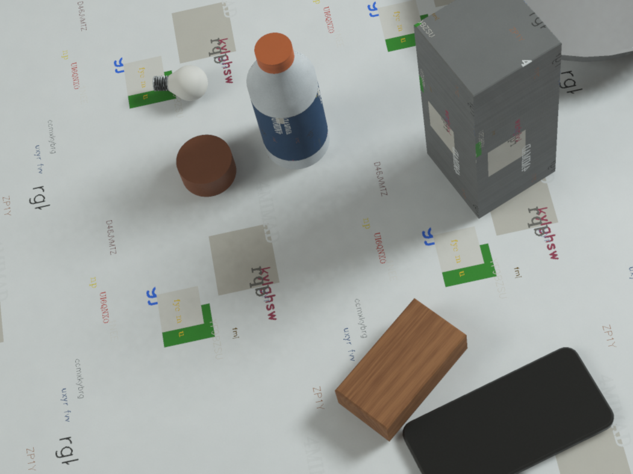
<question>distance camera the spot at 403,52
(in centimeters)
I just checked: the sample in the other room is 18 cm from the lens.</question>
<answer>Somewhere near 131.8 centimeters.</answer>
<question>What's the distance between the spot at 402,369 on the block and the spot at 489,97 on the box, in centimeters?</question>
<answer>Around 22.4 centimeters, point to point.</answer>
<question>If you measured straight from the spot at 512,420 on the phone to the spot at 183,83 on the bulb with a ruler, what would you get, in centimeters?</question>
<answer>roughly 41 centimeters</answer>
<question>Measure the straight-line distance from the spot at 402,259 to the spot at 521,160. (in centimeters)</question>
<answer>I get 12.7 centimeters.</answer>
